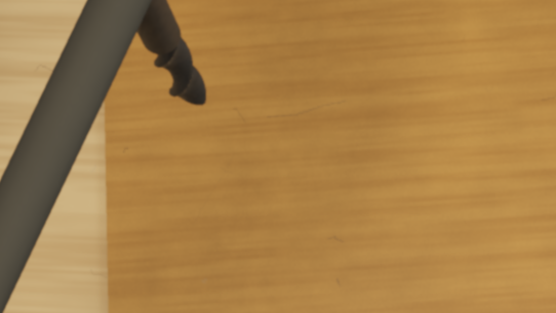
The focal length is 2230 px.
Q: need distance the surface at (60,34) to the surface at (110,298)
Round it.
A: Estimated: 0.13m.
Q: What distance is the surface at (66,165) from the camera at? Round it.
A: The camera is 0.51m from the surface at (66,165).
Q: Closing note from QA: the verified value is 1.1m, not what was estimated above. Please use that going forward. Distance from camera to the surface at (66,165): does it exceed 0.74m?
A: yes
